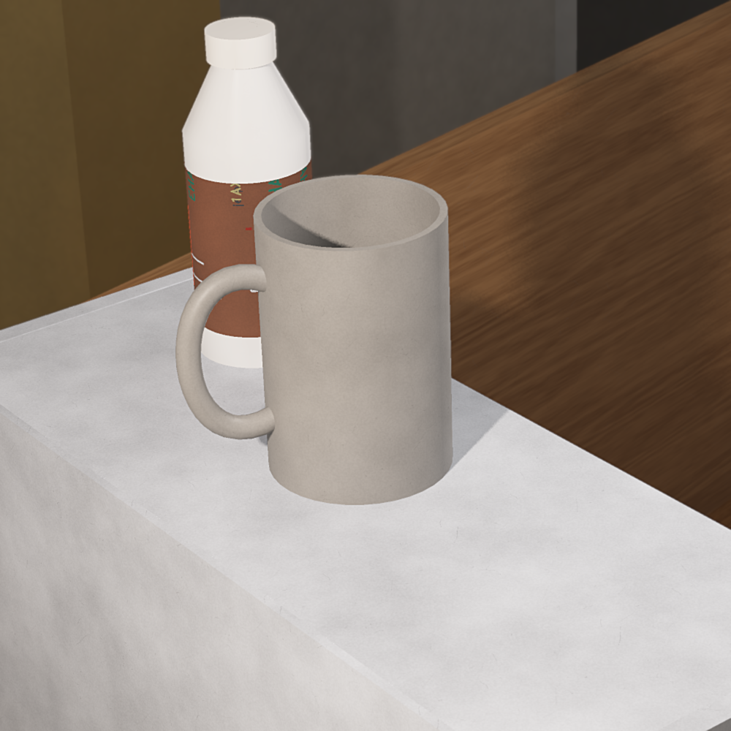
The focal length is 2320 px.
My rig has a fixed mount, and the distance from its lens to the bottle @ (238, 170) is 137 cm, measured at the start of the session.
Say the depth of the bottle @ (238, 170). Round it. 137 cm
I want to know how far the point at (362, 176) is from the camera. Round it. 130 cm
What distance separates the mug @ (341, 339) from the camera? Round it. 123 cm
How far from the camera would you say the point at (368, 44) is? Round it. 688 cm
